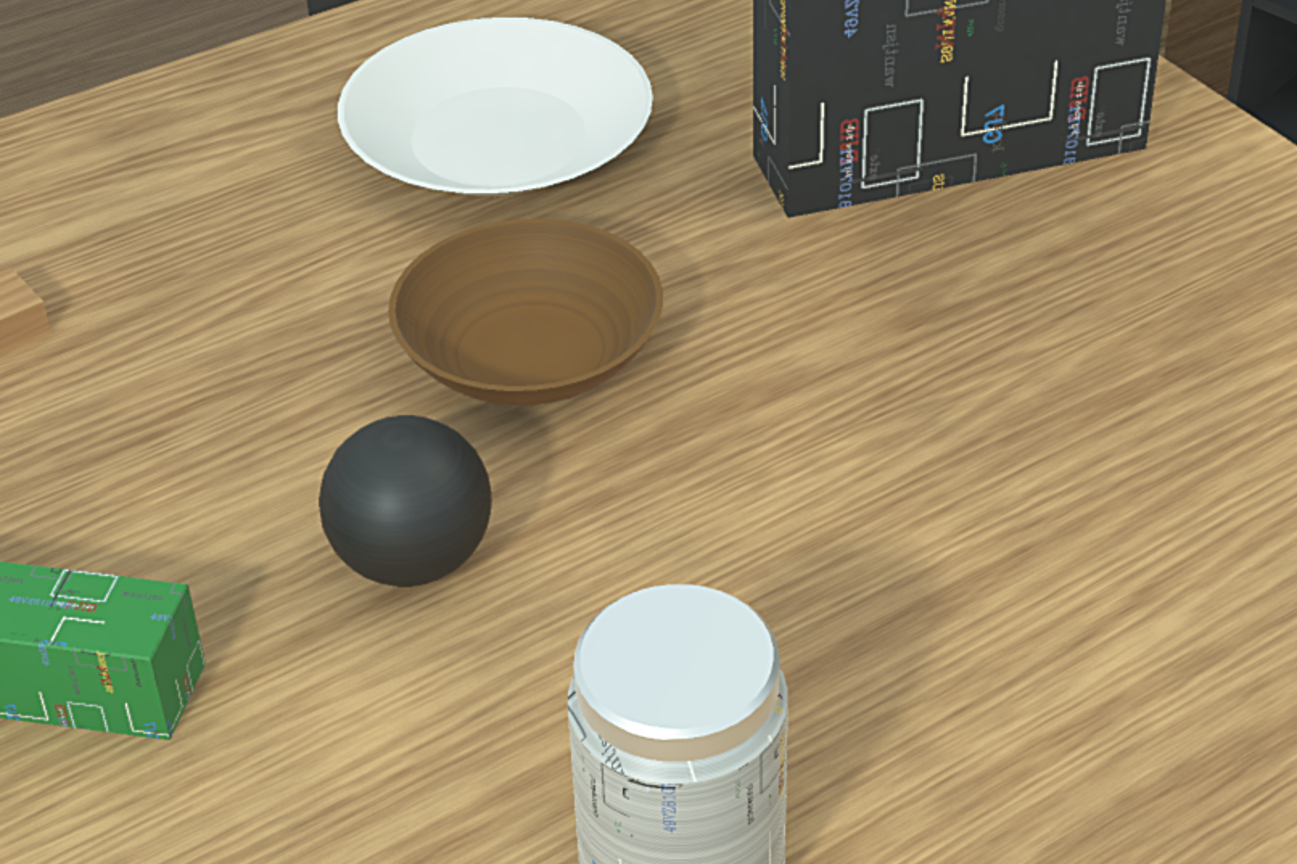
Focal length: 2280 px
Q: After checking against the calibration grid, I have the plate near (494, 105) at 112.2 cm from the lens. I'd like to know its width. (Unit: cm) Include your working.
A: Depth ≈ 112.2 cm (given)
Edges: (338, 106), (650, 106)
Size in pixels = 650 - 338 = 312 px
Real size = depth * size in pixels / focal length = 112.2 * 312 / 2280 = 15.4 cm
